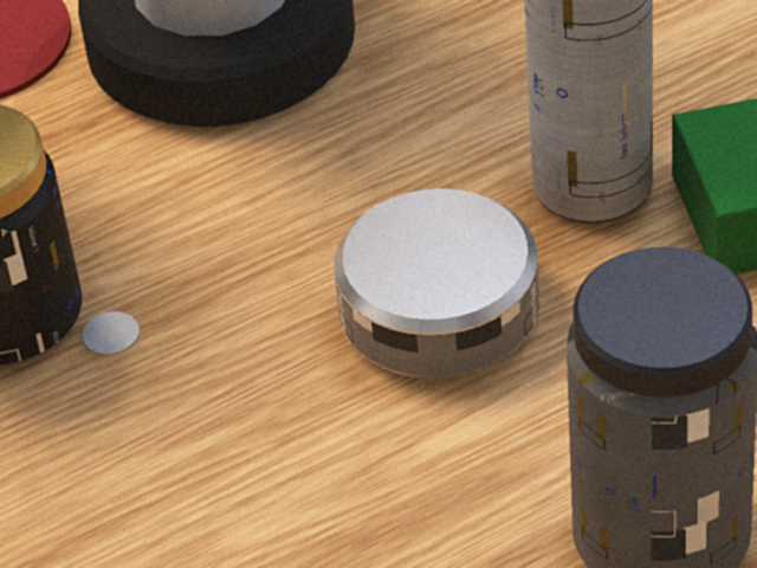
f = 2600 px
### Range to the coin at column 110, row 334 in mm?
about 1106 mm

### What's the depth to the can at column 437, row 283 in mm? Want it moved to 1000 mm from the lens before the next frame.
about 1066 mm

